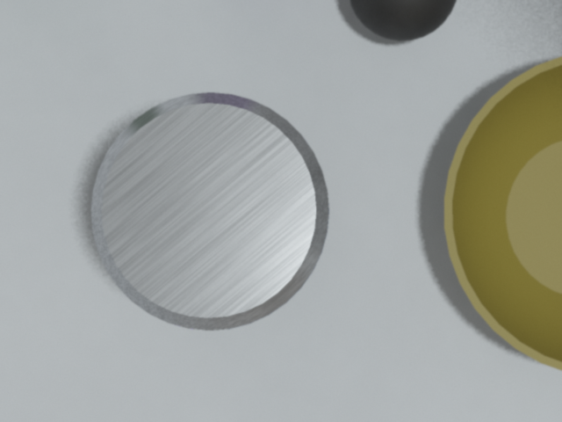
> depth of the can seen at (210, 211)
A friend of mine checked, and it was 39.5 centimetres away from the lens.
39.5 centimetres
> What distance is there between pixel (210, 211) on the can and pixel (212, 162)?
1.6 centimetres
